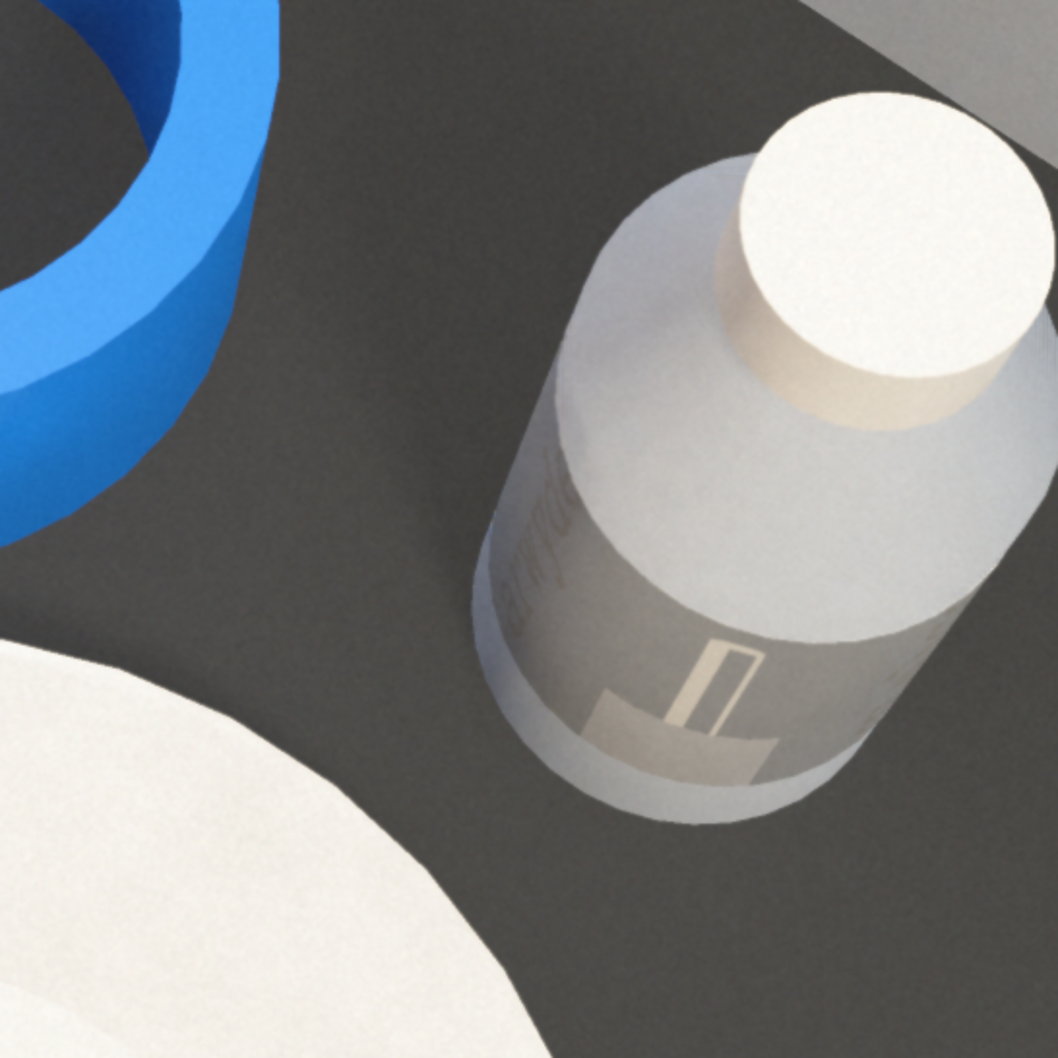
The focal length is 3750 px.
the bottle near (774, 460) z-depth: 368 mm
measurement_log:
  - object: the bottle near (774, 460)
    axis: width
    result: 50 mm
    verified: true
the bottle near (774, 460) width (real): 50 mm
